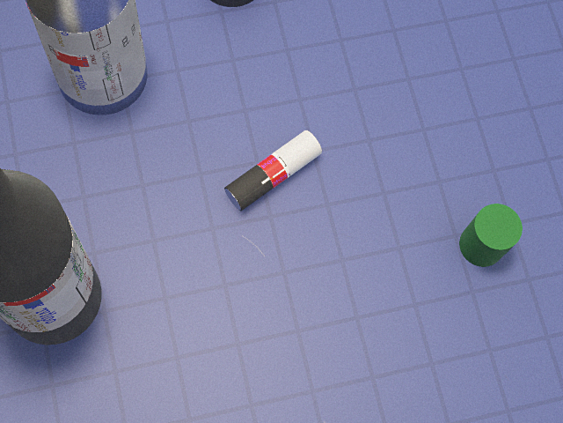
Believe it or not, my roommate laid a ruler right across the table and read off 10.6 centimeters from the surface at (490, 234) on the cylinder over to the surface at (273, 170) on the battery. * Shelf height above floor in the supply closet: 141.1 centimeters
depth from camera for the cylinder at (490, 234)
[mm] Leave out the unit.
431
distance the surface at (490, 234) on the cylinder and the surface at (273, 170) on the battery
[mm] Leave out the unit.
106
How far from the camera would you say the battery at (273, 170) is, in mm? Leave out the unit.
452
